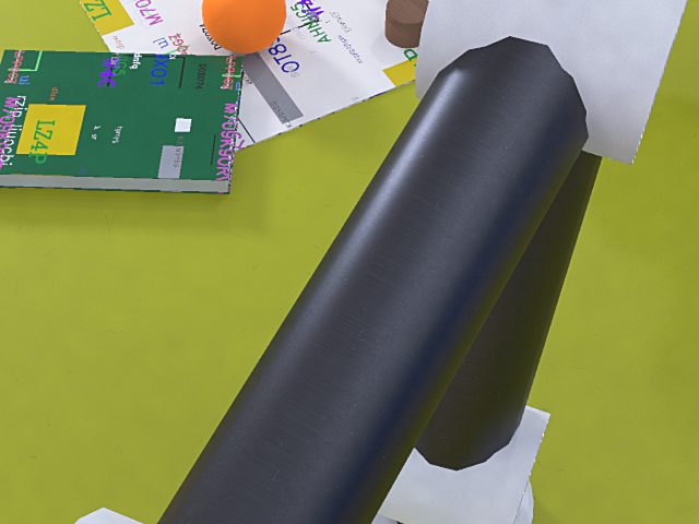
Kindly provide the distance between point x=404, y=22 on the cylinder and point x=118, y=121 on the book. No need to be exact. Approx. 29 centimetres
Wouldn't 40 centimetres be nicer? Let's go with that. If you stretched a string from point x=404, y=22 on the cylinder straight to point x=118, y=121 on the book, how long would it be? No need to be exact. Approx. 29 centimetres
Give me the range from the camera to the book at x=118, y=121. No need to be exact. Approx. 101 centimetres
